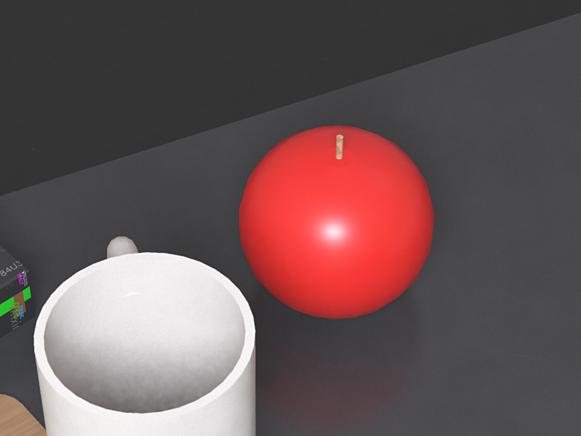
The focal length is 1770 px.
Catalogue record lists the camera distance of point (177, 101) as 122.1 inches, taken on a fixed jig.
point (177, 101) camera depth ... 122.1 inches
